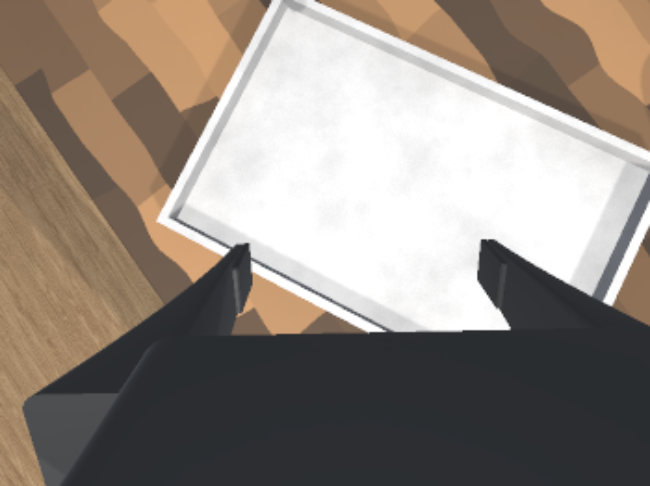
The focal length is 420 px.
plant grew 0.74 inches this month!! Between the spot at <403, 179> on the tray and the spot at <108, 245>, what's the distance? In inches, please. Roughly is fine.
Roughly 35 inches.

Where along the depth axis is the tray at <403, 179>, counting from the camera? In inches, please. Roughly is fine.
Roughly 10 inches.

